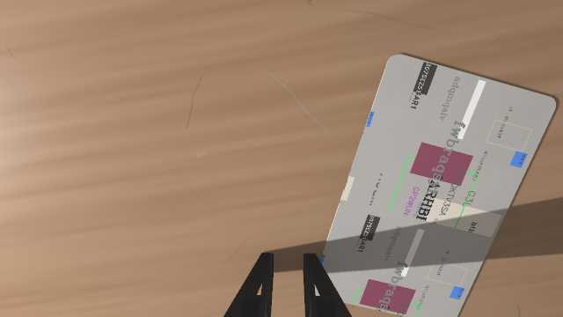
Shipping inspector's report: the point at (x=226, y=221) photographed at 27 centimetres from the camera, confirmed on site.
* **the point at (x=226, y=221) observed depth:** 27 centimetres
